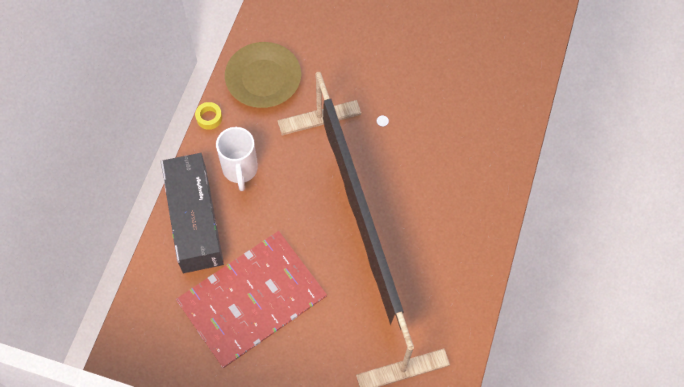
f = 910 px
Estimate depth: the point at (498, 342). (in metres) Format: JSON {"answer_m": 2.36}
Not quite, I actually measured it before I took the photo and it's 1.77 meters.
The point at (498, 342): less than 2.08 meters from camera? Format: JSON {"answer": true}
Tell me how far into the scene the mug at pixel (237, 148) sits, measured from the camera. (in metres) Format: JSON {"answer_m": 1.29}
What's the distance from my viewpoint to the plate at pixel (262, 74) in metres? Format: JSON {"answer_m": 1.35}
